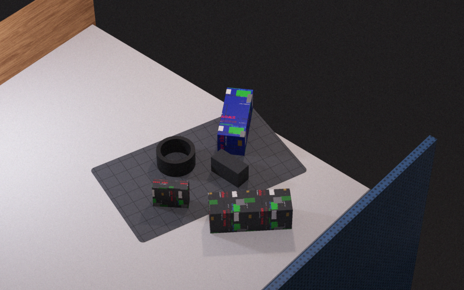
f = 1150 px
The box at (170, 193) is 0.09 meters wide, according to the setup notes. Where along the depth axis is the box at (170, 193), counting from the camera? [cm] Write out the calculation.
Real size ≈ 9.0 cm (given)
Edge pixels: (152, 192), (189, 194)
Apparent size = sqrt((189 - 152)^2 + (194 - 192)^2) = 37 px
Depth = focal length * real size / apparent size = 1150 * 9.0 / 37 = 279.7 cm
